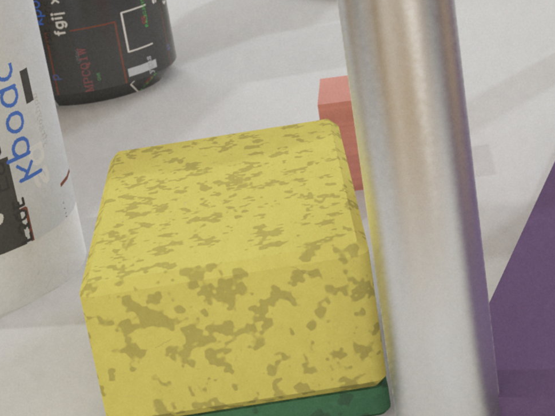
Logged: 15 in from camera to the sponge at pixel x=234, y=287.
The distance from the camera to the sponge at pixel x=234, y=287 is 15 in.
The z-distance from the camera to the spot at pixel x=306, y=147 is 18 in.
